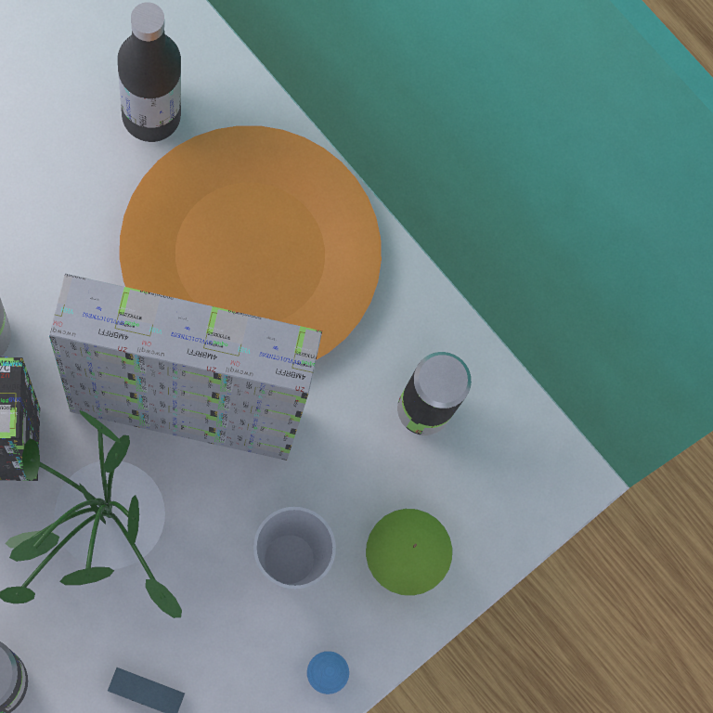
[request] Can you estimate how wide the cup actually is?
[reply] Roughly 0.08 m
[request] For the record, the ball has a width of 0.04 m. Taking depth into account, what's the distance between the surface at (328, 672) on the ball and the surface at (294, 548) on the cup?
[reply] Roughly 0.14 m
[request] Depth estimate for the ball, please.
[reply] Roughly 1.74 m
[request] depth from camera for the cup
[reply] Roughly 1.8 m
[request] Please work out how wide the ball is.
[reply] 0.04 m
